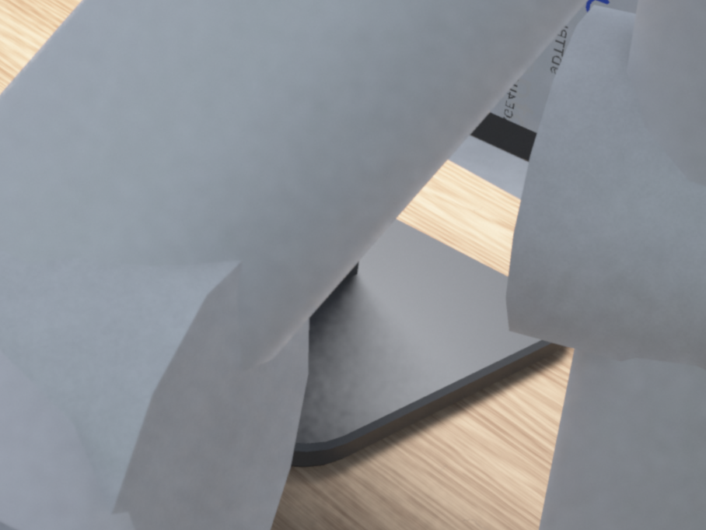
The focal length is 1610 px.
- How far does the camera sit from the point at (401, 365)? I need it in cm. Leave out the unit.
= 60.8
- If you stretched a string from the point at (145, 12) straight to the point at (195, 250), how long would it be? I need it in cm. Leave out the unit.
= 3.6
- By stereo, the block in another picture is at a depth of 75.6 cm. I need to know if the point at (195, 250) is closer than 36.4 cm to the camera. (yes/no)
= Yes.
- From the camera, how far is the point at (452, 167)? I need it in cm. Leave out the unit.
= 80.1
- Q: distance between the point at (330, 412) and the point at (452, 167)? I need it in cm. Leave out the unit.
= 25.5
